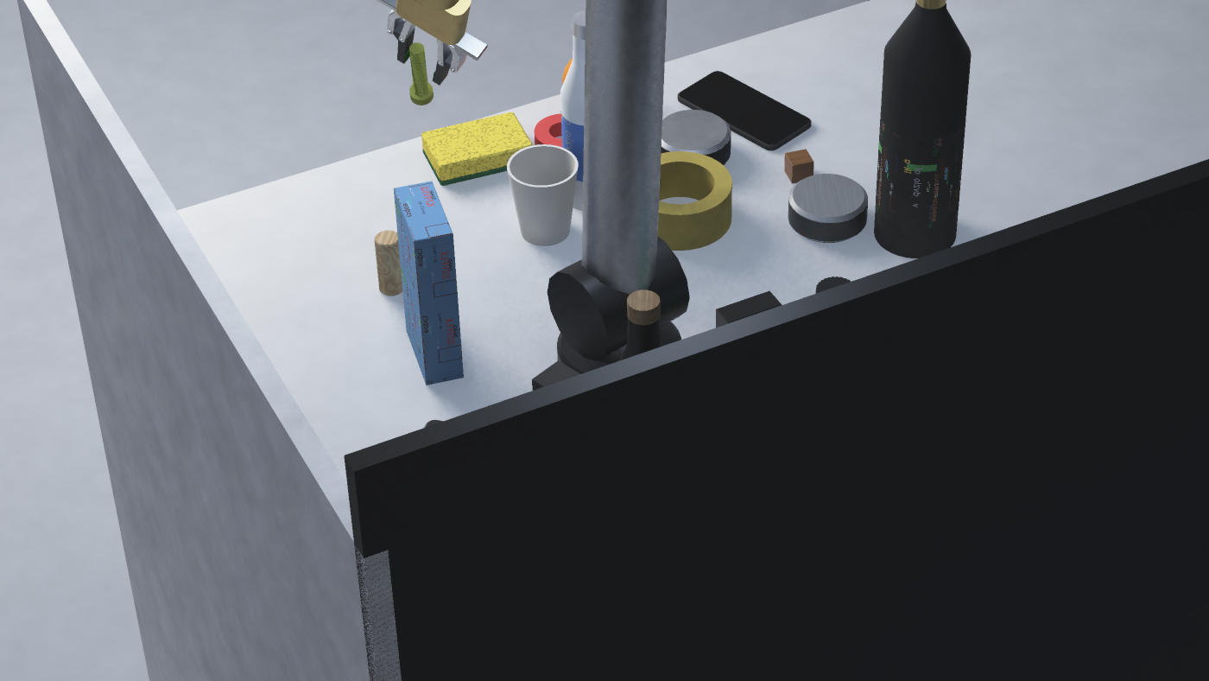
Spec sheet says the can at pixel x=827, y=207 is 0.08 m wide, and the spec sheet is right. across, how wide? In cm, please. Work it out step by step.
True span = 8.0 cm (as stated)
No estimate is needed, so the answer is 8.0 cm.
